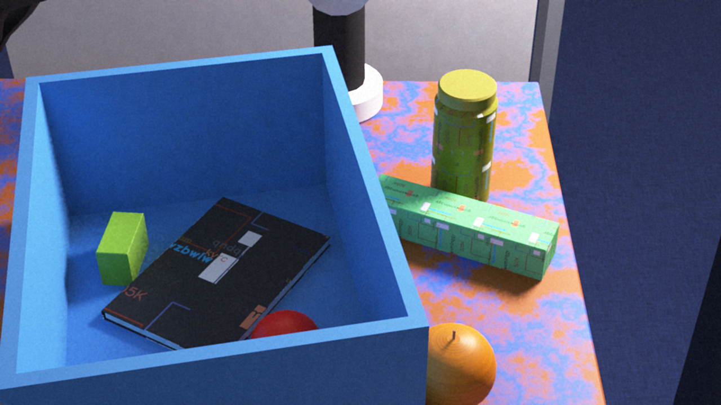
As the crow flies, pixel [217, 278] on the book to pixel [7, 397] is 32.5 cm.
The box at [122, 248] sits 99.6 cm from the camera.
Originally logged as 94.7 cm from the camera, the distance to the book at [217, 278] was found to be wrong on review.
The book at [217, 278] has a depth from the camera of 100.9 cm.
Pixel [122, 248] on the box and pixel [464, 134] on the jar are 35.3 cm apart.
